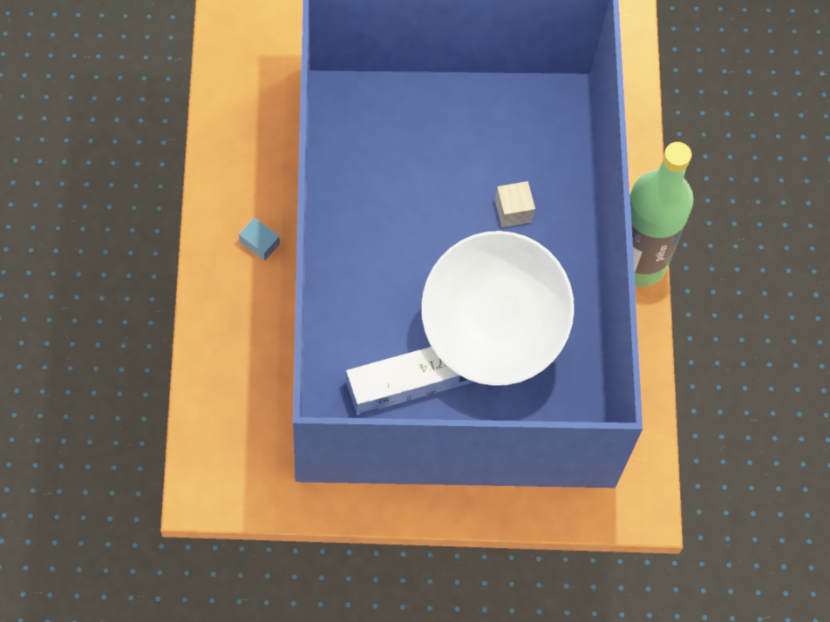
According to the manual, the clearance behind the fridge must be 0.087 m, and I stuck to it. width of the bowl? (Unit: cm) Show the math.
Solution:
Depth ≈ 237.3 cm
Edges: (422, 307), (573, 307)
Apparent span = 573 − 422 = 151 px
Focal length ≈ 1910 px
True span = depth × apparent span / focal length = 237.3 × 151 / 1910 = 18.8 cm
